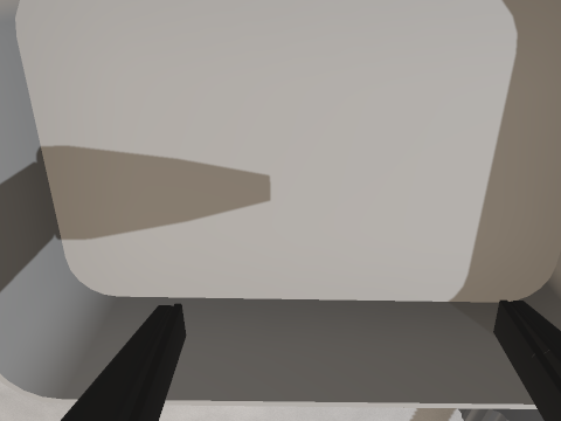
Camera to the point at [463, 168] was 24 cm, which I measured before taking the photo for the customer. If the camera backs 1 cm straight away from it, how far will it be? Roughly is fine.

25 cm.

